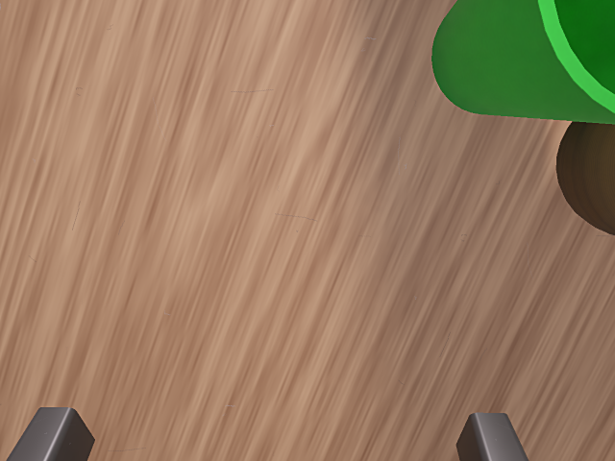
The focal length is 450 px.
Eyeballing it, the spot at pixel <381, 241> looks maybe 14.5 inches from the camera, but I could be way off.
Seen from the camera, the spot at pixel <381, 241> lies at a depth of 7.4 inches.
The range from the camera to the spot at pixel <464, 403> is 8 inches.
